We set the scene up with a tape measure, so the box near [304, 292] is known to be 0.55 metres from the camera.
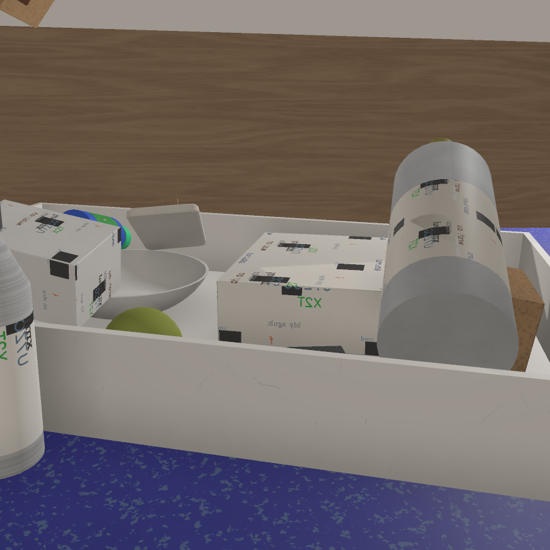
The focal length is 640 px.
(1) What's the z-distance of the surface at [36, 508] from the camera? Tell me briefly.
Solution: The depth is 0.353 metres.
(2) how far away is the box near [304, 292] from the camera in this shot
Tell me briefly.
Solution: Depth: 0.55 metres.
